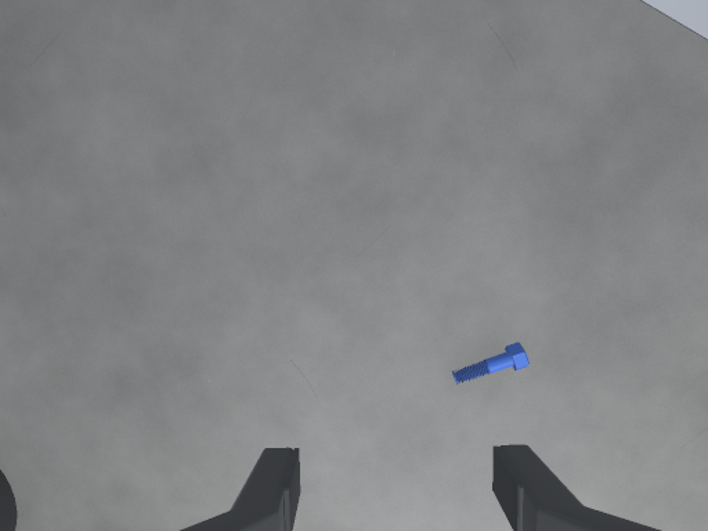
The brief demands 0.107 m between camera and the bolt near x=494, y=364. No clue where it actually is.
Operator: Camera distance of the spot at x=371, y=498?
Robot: 0.239 m
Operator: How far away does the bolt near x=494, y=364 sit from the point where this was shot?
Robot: 0.217 m
